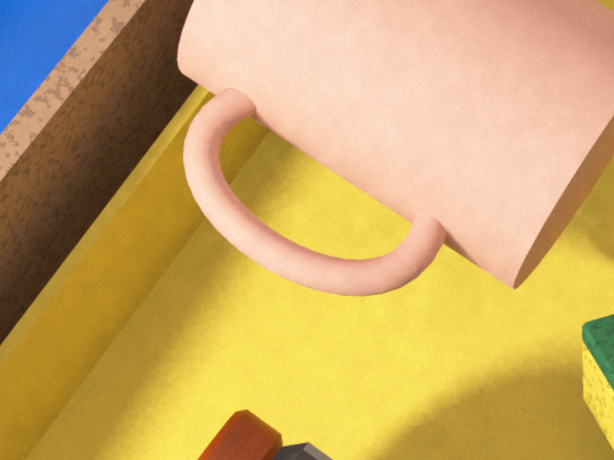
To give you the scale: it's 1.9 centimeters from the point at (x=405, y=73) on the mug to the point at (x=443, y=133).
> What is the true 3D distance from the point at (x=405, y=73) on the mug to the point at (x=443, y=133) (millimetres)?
19 millimetres
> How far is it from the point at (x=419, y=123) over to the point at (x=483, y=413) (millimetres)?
102 millimetres
